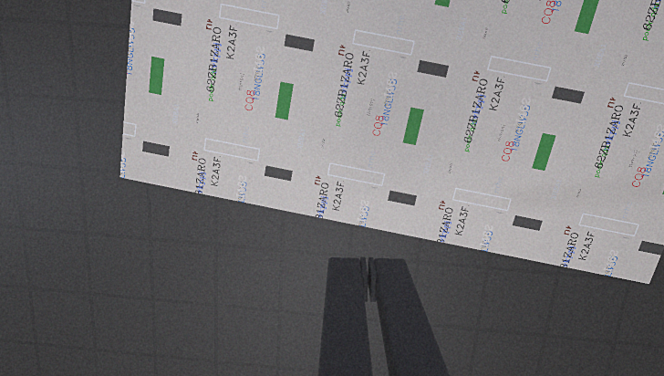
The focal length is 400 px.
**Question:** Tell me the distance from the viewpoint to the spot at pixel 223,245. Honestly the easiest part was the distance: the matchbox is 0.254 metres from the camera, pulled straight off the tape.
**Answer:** 0.23 metres

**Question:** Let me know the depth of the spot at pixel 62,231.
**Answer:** 0.236 metres

